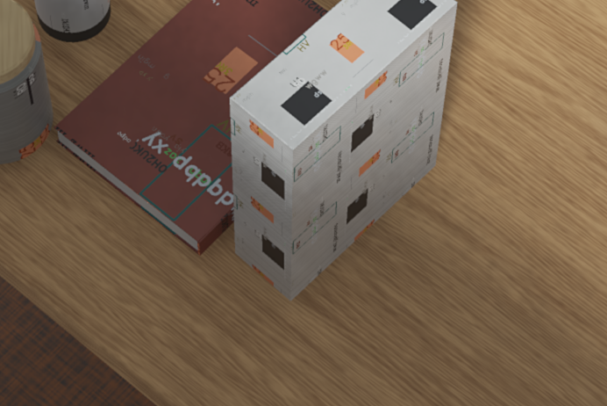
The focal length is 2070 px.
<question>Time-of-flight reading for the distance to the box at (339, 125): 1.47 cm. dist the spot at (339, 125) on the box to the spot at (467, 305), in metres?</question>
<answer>0.24 metres</answer>
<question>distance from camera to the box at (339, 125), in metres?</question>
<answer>I think there's been a mix-up: it looks like 1.47 metres, not 1.47 cm.</answer>
